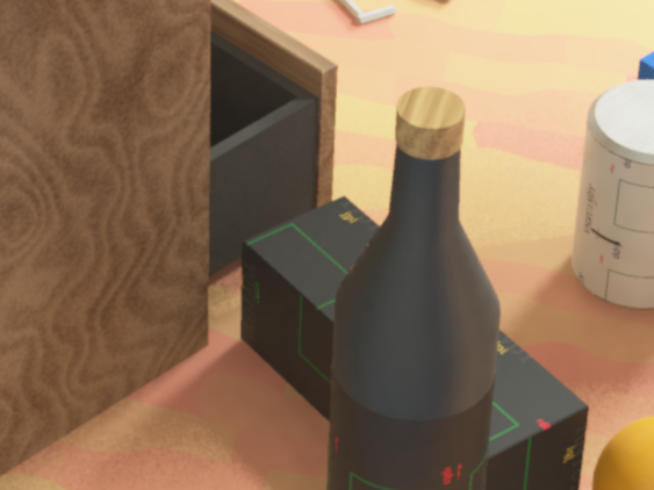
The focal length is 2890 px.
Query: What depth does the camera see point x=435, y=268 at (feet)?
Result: 4 feet
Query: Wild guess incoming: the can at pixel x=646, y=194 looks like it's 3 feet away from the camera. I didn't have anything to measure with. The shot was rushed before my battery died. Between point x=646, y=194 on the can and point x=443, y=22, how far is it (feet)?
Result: 1 foot
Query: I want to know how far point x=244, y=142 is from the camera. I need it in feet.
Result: 5 feet
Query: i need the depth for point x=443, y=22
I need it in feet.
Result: 6 feet
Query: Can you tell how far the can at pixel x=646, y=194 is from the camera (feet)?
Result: 5 feet
